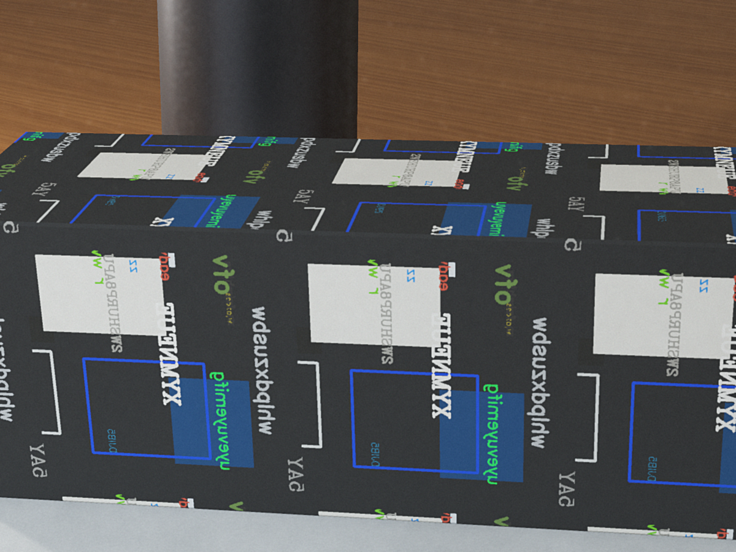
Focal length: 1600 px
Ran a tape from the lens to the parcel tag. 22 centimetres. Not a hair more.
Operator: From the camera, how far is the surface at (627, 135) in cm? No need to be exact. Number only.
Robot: 121
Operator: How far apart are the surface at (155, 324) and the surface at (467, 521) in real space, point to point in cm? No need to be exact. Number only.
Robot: 9
